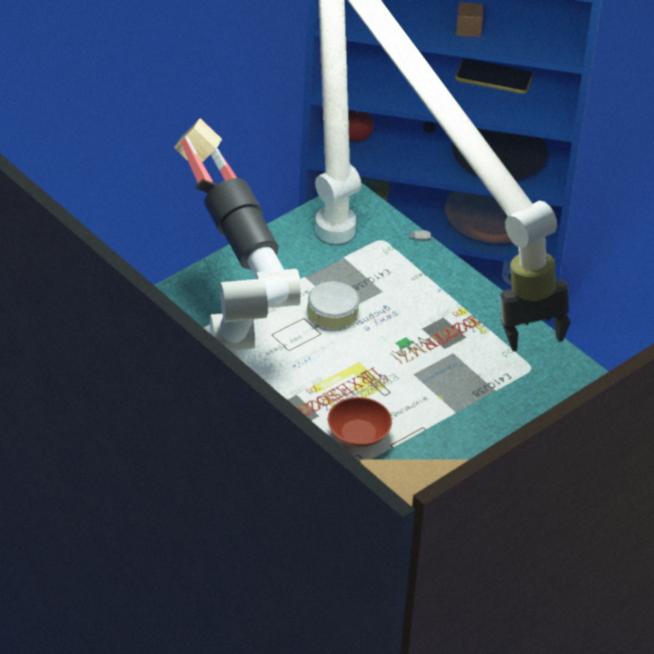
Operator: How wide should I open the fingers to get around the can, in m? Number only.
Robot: 0.08
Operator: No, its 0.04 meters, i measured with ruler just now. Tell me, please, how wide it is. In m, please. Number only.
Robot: 0.04
